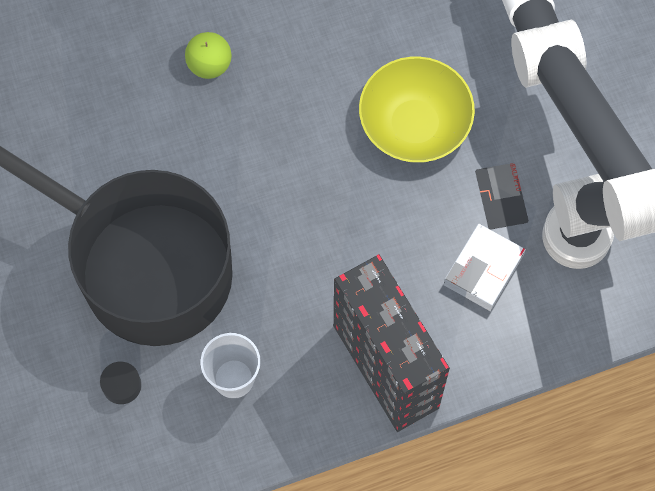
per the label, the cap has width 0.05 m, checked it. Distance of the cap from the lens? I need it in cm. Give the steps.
Physical span = 5.0 cm (given)
Edge pixels: (103, 391), (138, 374)
Span in the image = sqrt((138 - 103)^2 + (391 - 374)^2) = 39 px
Focal length: about 1700 px
Distance = focal length * physical span / span in the image = 1700 * 5.0 / 39 = 217.9 cm
